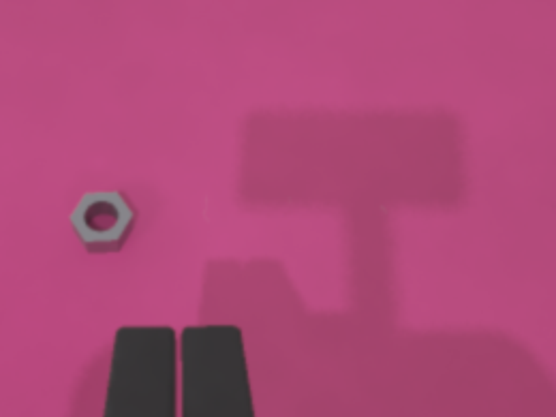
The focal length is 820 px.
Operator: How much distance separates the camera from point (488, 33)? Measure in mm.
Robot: About 358 mm.
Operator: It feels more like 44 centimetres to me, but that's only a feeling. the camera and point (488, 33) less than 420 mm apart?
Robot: yep
